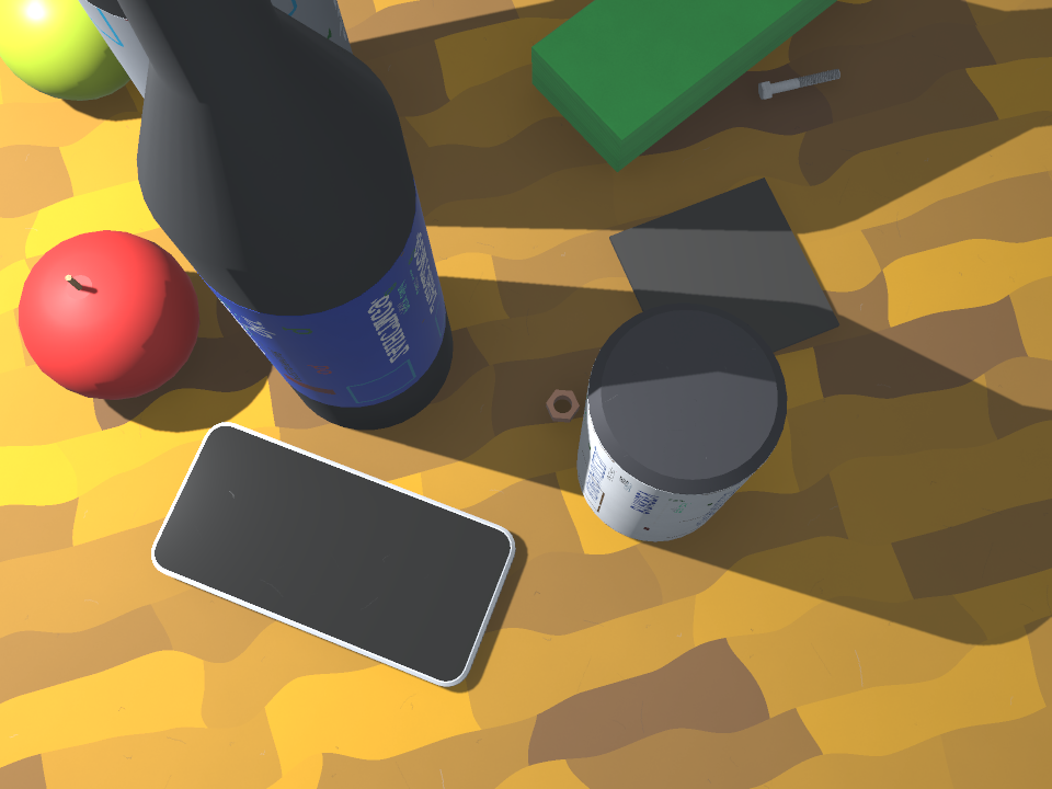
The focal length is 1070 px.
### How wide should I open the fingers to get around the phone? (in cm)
That'd be about 7 cm.

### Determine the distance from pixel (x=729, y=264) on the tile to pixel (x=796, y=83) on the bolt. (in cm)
About 9.8 cm.

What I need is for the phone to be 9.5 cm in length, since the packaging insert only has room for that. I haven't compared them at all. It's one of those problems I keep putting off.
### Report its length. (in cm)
14.5 cm, roughly.

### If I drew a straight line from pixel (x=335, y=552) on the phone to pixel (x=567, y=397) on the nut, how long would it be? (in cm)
They're about 12 cm apart.

